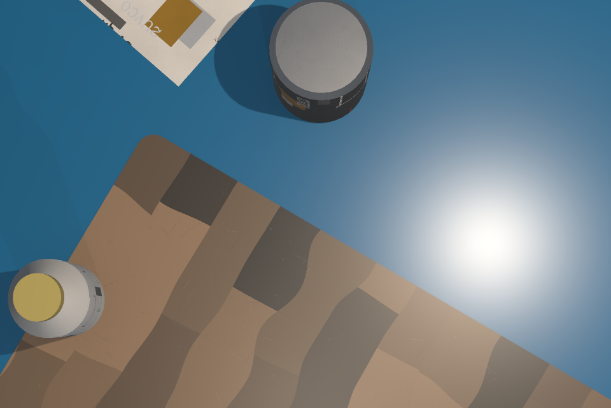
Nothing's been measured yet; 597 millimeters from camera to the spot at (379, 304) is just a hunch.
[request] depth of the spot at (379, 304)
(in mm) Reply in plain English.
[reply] The scene depth at the spot at (379, 304) is 1084 millimeters.
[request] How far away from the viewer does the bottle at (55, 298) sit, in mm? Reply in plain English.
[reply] The camera sees the bottle at (55, 298) at a depth of 959 millimeters.
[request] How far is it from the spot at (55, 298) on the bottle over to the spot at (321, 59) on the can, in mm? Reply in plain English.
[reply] As the crow flies, the spot at (55, 298) on the bottle to the spot at (321, 59) on the can is 223 millimeters.
